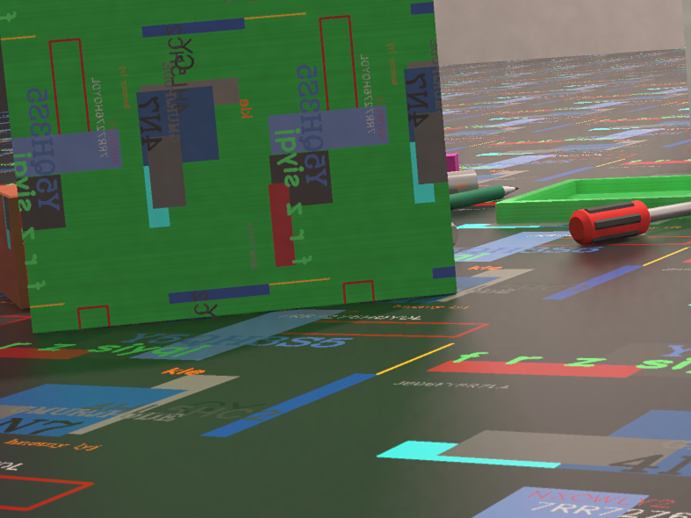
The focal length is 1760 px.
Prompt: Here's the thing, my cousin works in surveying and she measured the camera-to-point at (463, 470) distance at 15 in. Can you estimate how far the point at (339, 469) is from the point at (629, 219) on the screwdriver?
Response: Roughly 14.2 in.

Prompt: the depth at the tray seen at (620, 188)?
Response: Roughly 35.1 in.

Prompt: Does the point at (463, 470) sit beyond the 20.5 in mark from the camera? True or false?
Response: False.

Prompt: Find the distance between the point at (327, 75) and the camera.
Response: Roughly 24.1 in.

